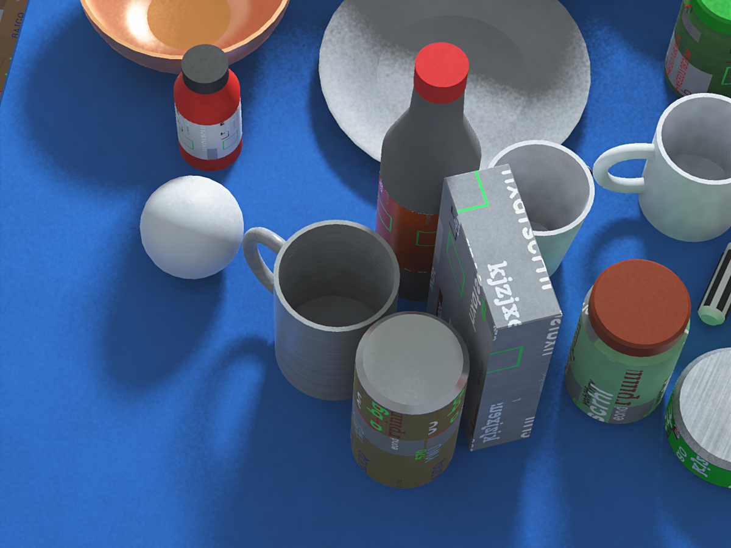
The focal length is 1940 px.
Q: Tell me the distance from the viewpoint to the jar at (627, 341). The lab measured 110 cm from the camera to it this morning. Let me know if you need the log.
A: 110 cm
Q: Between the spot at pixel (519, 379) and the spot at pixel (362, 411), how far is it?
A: Roughly 9.1 cm
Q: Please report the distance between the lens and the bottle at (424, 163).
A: Roughly 109.6 cm
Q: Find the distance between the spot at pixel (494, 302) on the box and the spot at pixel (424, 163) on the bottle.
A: Roughly 10.2 cm
